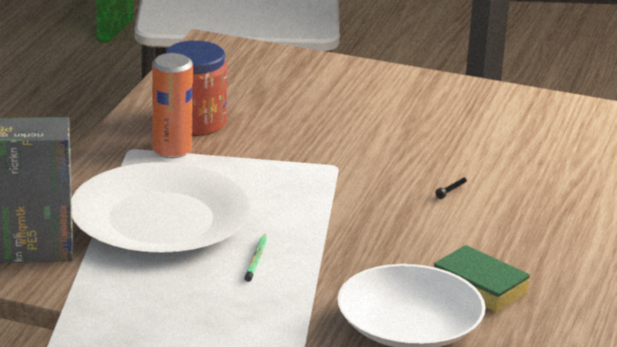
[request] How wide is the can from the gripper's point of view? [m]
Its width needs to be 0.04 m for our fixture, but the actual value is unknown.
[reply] Maybe 0.05 m.
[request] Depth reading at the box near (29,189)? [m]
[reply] That's 2.16 m.
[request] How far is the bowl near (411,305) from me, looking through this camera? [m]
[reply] Looks like 2.14 m.
